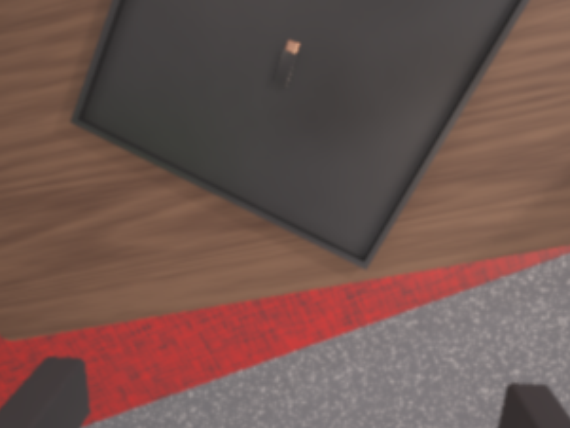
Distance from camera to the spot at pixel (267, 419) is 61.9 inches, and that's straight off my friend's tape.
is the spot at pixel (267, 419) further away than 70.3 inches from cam no
